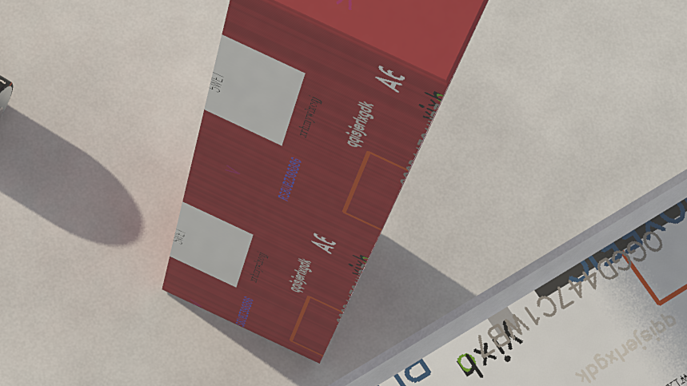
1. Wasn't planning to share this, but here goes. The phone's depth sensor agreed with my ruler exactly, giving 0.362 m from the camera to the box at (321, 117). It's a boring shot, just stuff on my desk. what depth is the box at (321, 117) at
0.362 m
